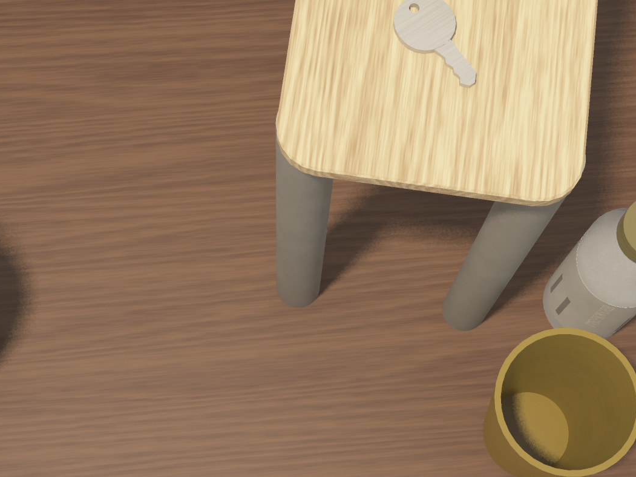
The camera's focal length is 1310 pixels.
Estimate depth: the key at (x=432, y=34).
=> approx. 50 cm
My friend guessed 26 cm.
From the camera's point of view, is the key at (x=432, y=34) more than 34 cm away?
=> yes
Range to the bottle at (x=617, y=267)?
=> approx. 62 cm
